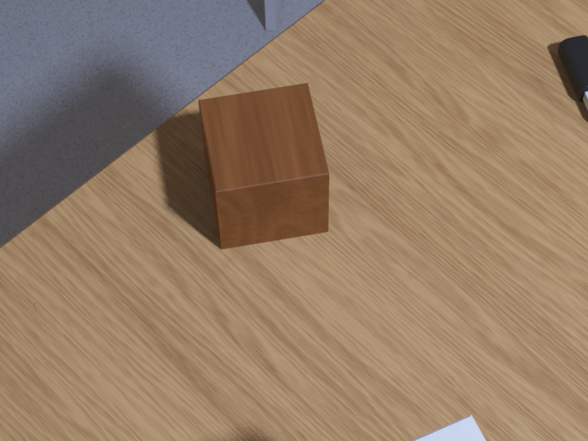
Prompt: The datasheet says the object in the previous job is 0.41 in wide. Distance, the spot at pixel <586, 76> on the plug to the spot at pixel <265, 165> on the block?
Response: 7.5 in

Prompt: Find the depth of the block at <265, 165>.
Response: 26.6 in

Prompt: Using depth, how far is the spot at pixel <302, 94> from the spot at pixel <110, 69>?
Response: 49 in

